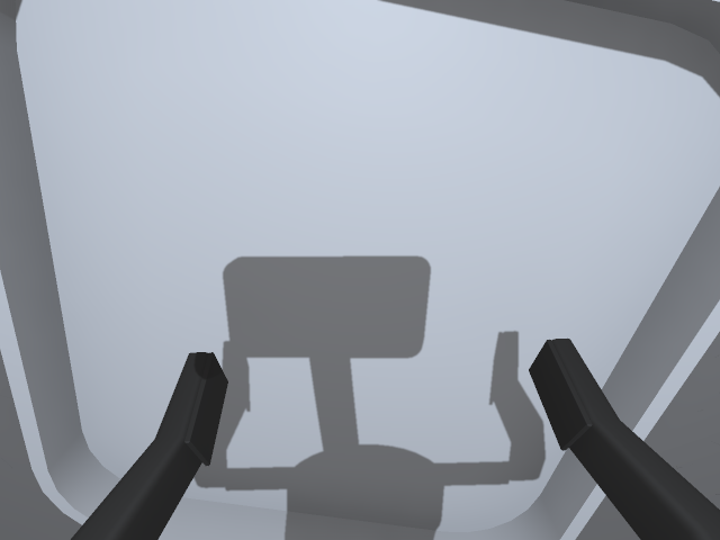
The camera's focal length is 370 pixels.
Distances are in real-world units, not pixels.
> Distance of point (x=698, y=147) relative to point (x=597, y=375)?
100 mm
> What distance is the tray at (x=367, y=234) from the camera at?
145 mm
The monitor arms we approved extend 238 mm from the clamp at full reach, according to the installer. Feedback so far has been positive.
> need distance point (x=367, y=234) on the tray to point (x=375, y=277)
19 mm
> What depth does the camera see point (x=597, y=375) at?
172 mm
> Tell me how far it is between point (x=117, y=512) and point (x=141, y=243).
95 mm
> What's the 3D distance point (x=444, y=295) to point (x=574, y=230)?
54 mm
